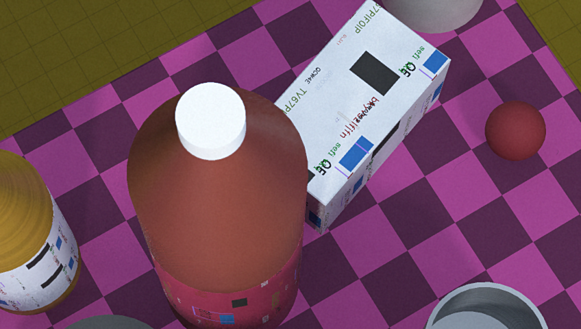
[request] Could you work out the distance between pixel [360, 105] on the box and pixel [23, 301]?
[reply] 239 mm
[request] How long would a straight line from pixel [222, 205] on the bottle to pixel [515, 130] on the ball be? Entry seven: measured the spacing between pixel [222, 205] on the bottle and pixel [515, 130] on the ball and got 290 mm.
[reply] 290 mm
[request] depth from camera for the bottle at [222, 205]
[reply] 573 mm
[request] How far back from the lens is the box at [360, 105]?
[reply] 780 mm
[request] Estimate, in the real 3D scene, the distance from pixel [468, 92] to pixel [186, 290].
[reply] 264 mm
